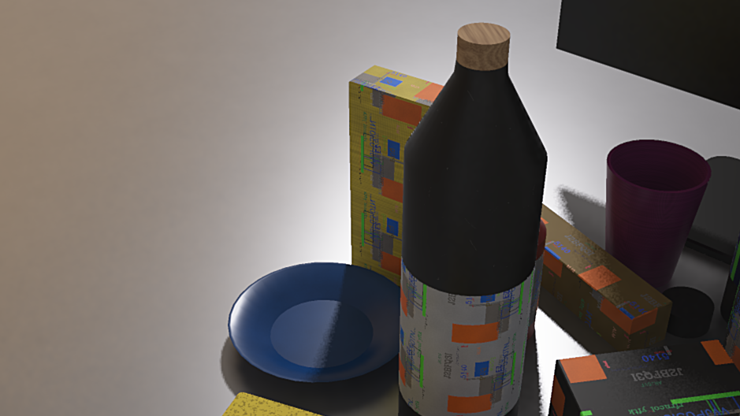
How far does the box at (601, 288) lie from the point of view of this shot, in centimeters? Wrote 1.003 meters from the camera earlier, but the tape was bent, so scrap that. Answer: Roughly 80.9 centimeters.
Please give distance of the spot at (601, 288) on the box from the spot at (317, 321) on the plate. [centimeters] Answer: roughly 23.4 centimeters
